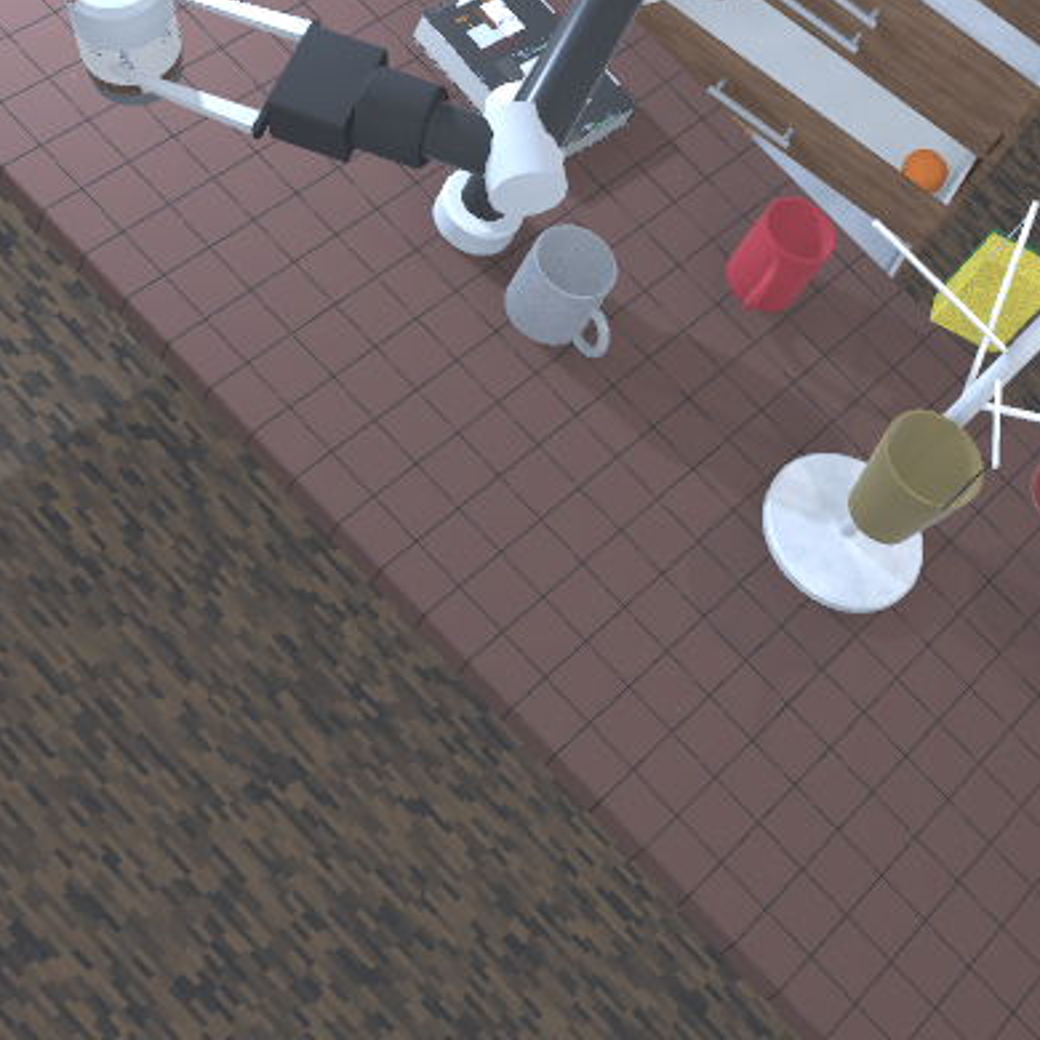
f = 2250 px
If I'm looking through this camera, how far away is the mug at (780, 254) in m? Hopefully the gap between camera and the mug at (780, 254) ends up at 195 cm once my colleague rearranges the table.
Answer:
2.06
